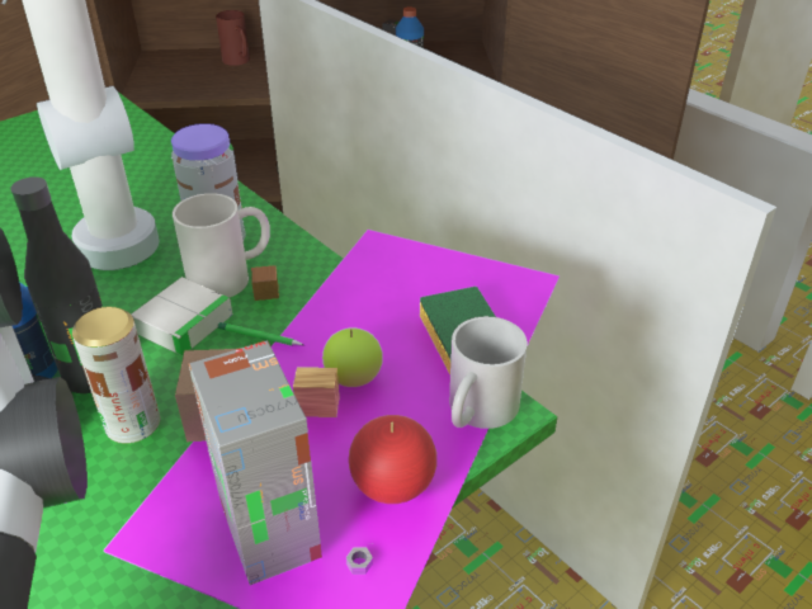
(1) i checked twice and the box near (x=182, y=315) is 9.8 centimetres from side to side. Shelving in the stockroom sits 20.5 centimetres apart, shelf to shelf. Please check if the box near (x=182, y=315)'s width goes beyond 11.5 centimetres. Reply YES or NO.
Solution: NO
